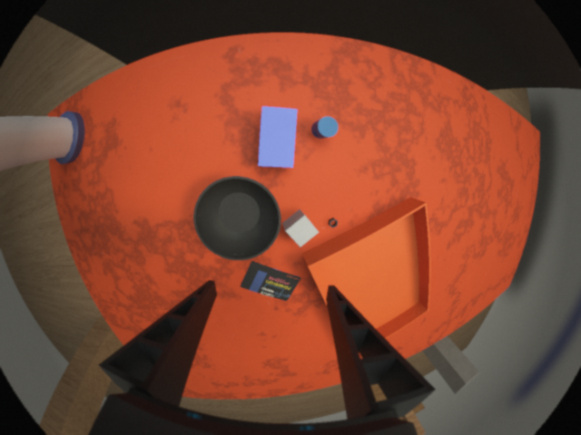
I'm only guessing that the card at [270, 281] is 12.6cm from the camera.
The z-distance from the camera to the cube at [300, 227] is 25.7cm.
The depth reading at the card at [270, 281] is 31.1cm.
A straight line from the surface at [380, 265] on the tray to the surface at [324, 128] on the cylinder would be 25.7cm long.
